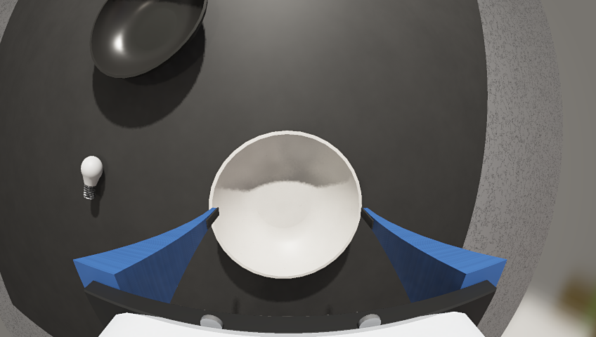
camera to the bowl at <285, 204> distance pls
24.1 cm
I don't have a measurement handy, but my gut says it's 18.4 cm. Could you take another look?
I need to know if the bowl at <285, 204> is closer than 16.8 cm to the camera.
no
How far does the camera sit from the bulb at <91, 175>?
18 cm
